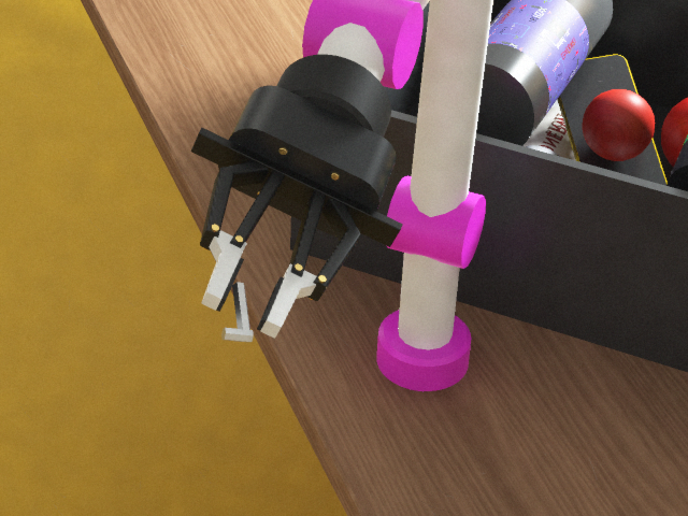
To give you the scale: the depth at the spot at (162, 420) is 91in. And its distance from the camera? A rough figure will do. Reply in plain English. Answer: It's 91in away.
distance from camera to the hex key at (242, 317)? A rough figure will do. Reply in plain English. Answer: It's 36in away.
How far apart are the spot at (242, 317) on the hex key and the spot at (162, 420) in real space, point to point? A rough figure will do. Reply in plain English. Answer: Straight line: 56in.
